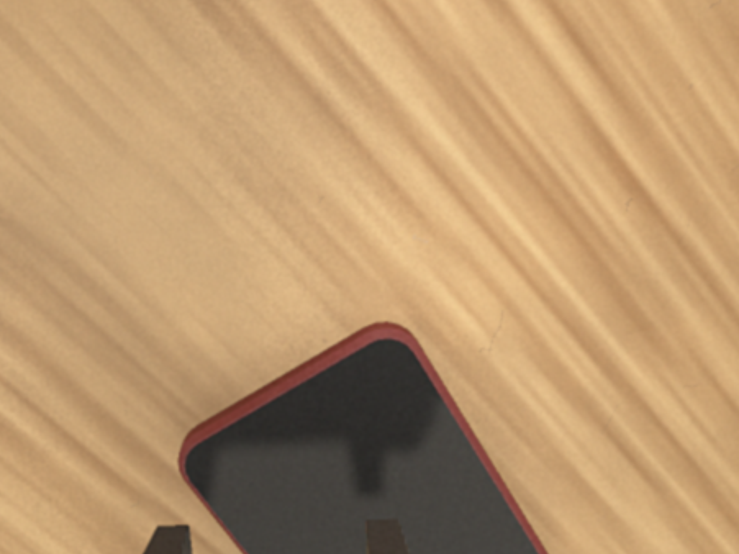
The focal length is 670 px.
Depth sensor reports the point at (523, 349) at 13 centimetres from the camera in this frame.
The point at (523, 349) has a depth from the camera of 13 centimetres.
